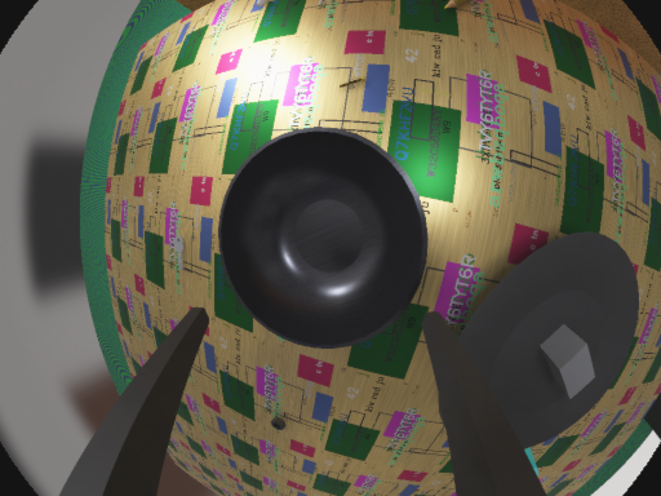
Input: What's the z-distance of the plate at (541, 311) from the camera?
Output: 13.8 cm.
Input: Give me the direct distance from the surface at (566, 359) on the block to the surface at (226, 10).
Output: 53.3 cm.
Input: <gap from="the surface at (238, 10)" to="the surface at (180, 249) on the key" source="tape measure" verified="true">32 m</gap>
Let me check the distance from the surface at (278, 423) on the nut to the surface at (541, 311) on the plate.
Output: 30.5 cm.
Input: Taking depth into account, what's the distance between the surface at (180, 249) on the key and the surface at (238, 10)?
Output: About 32.4 cm, going by the photo. Is 32 m a typo?
